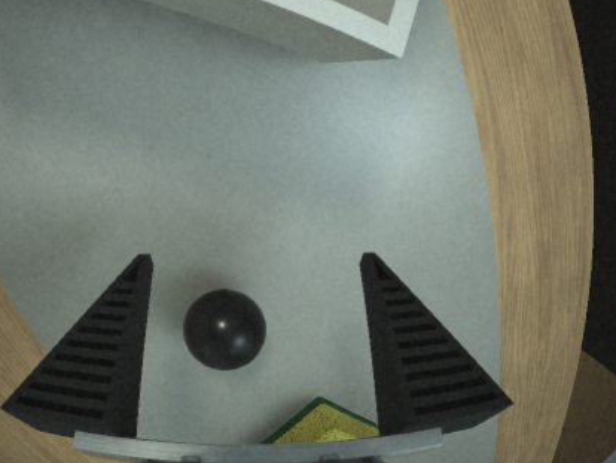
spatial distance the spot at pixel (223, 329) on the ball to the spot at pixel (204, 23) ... 13 cm
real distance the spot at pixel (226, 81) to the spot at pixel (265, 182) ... 5 cm
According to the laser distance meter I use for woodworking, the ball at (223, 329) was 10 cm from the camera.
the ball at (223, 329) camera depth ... 10 cm
